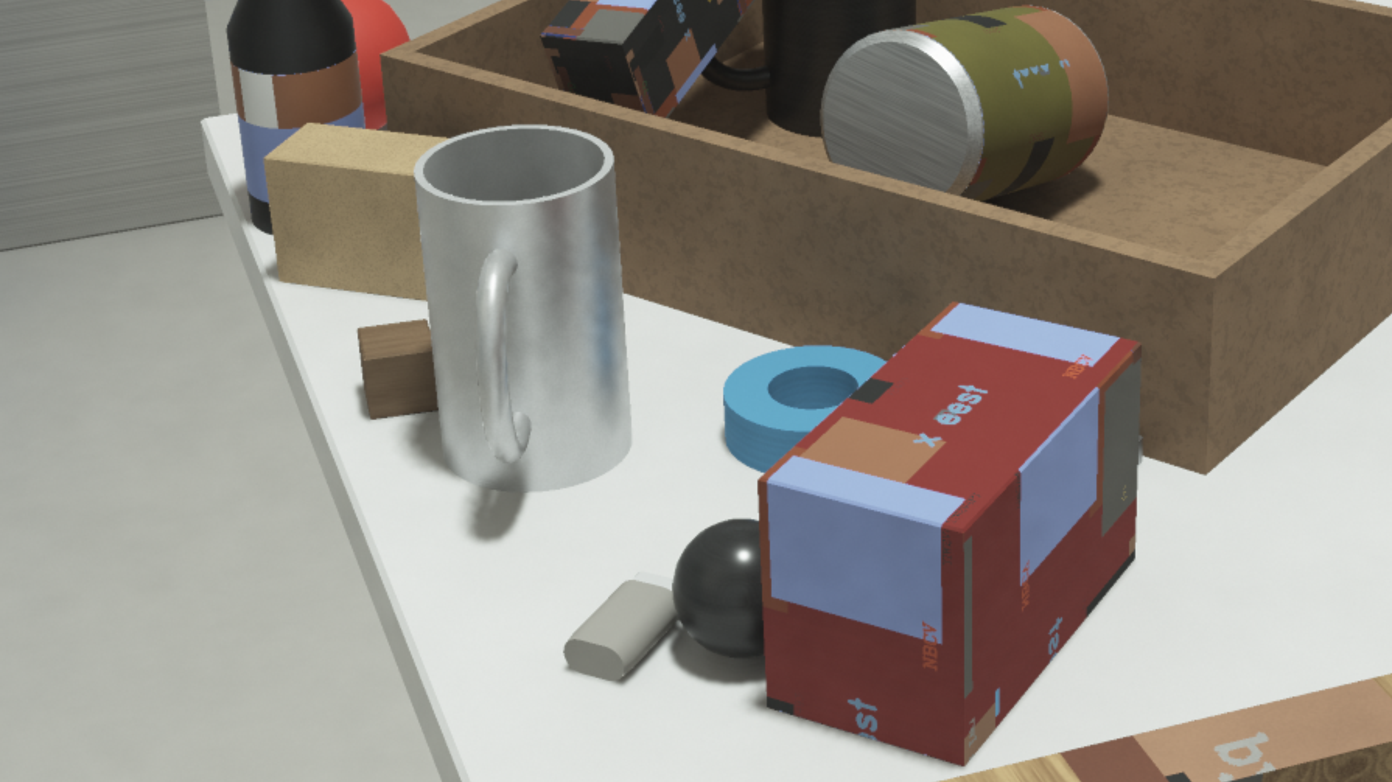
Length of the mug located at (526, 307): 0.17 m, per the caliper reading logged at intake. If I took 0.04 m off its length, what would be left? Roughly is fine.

0.13 m

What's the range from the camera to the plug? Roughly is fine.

1.12 m

